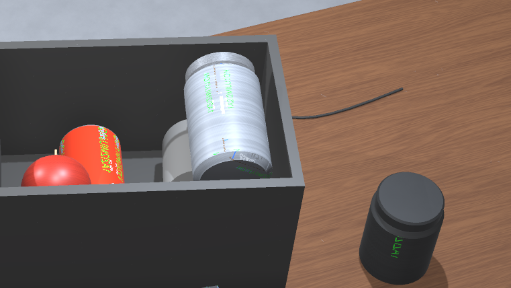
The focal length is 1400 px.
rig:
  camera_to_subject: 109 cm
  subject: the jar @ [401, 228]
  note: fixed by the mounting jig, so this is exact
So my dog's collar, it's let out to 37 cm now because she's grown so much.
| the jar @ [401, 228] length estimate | 9 cm |
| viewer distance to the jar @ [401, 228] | 109 cm |
